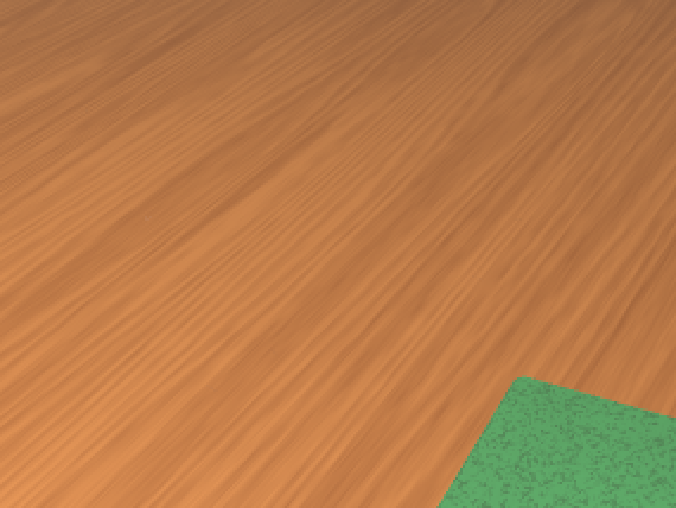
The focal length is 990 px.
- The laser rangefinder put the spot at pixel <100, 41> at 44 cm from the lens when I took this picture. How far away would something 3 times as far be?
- 132 cm
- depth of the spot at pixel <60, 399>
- 25 cm
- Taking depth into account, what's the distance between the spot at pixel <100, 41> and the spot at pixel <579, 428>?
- 32.2 cm
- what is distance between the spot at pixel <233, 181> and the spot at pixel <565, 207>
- 10.8 cm
